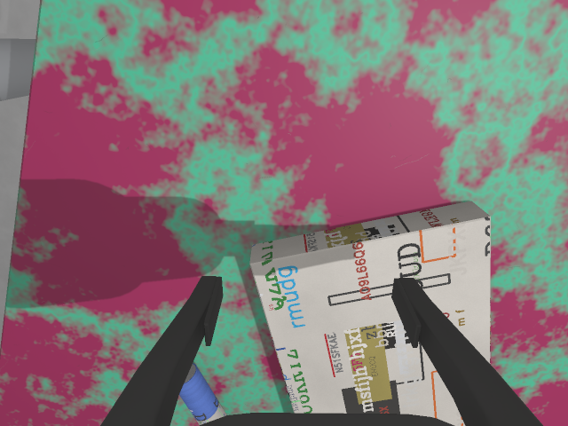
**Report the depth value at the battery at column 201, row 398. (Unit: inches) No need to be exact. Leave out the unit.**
11

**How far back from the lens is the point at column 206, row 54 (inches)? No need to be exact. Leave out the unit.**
8

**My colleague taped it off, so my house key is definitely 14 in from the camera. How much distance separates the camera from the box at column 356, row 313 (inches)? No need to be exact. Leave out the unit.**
10

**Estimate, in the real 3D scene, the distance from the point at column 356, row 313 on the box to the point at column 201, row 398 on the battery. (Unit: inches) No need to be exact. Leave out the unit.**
5

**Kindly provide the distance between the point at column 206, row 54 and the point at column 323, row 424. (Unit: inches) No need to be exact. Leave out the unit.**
7

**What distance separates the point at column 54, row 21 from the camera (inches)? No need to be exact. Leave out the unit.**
8

